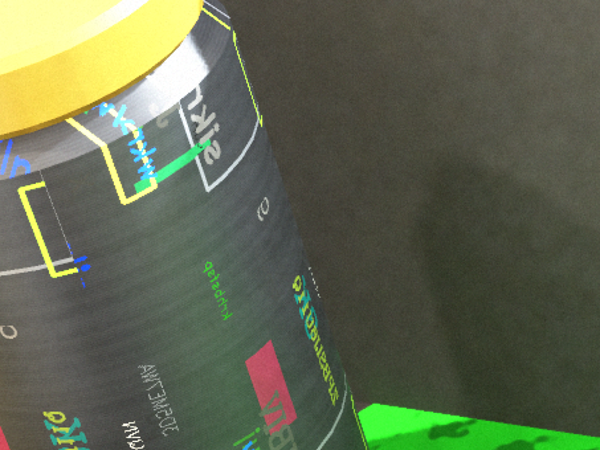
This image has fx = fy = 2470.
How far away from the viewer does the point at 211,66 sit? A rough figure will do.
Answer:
Roughly 44 centimeters from the viewpoint.
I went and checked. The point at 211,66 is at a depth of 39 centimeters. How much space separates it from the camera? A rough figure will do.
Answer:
The stated value is 39 centimeters.
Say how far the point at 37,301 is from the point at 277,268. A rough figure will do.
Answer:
4 centimeters
